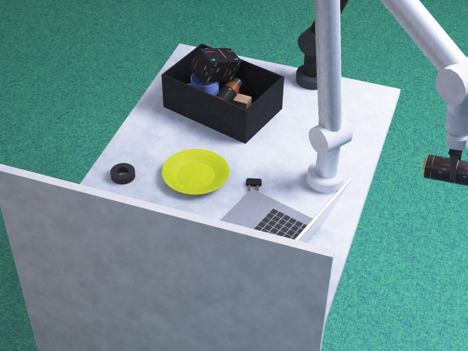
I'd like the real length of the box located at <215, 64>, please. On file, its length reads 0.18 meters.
0.18 meters
